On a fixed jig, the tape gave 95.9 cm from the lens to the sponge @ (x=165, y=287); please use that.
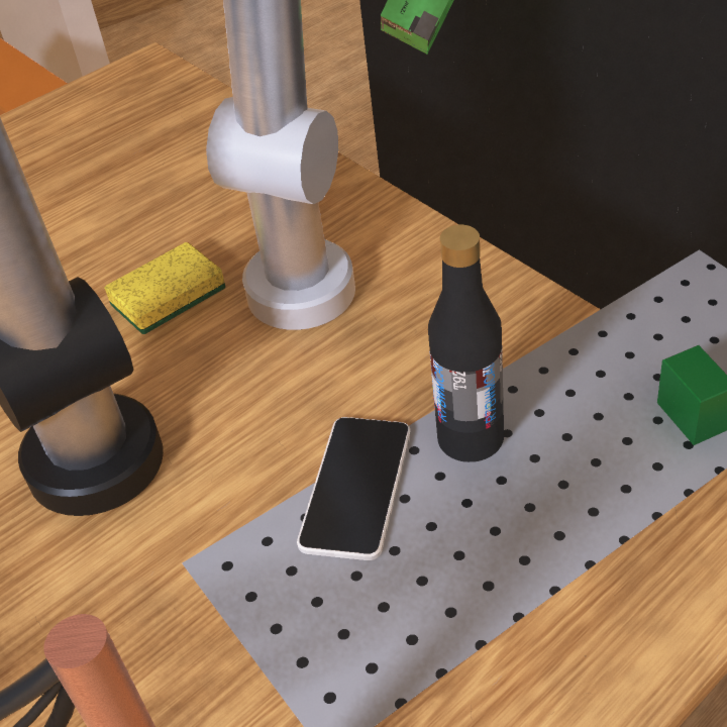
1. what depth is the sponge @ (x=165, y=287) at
95.9 cm.
